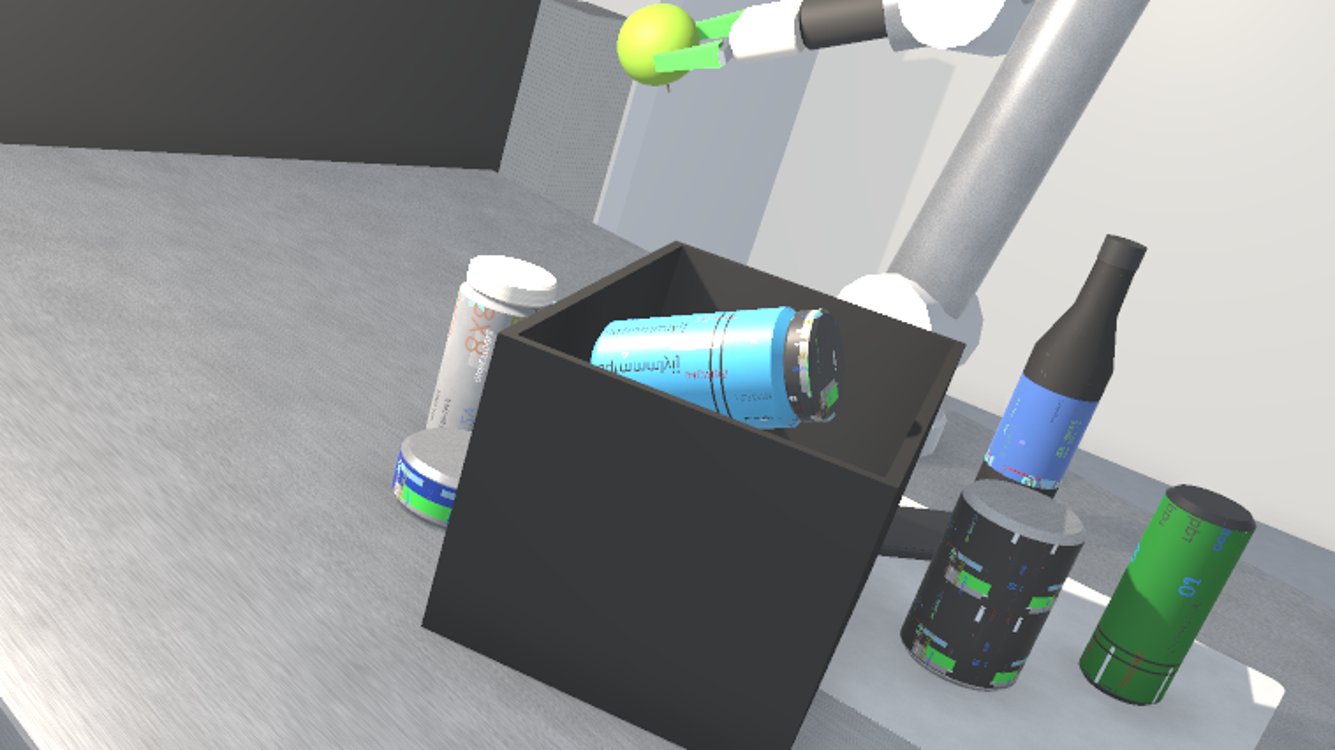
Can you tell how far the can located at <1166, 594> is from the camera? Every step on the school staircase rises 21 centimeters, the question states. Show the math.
True size ≈ 13.9 cm
Edges: (1110, 696), (1219, 495)
Size in pixels = √((1219 − 1110)² + (696 − 495)²) = 229 px
Focal length ≈ 1370 px
Distance from the camera = focal length × true size / size in pixels = 1370 × 13.9 / 229 = 83.2 cm
